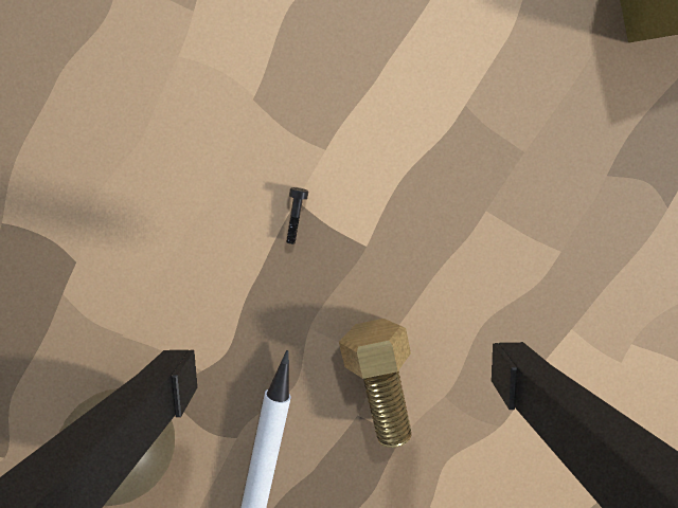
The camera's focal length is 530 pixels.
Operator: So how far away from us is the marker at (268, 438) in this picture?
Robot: 23.7 cm
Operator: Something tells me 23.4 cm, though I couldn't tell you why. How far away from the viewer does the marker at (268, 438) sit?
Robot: 23.7 cm
